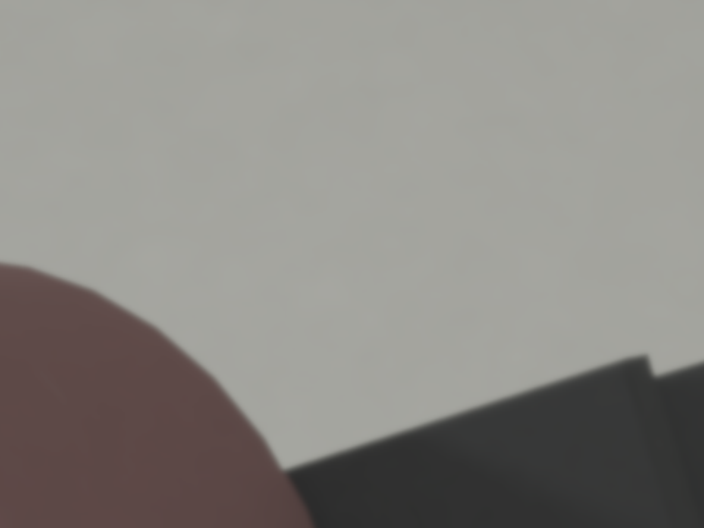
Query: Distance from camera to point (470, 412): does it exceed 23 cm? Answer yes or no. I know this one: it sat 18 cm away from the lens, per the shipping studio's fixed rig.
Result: No
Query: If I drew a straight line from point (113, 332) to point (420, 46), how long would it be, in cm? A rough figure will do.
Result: Around 162 cm
